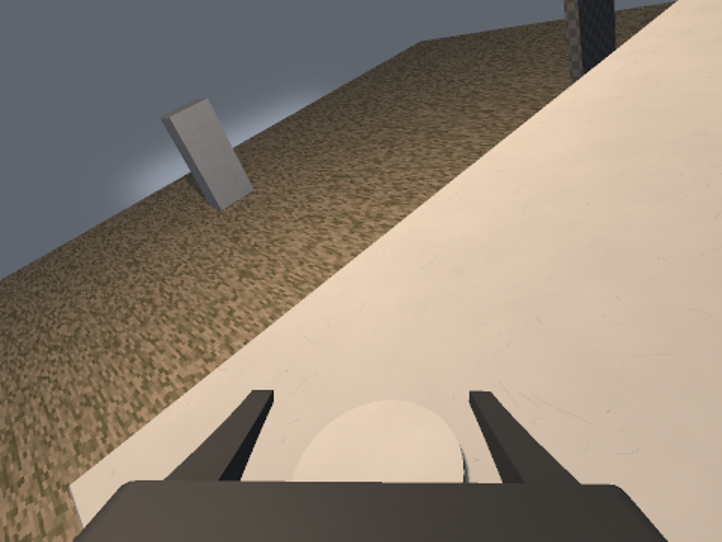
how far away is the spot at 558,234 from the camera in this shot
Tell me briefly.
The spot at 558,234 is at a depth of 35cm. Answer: 35cm.
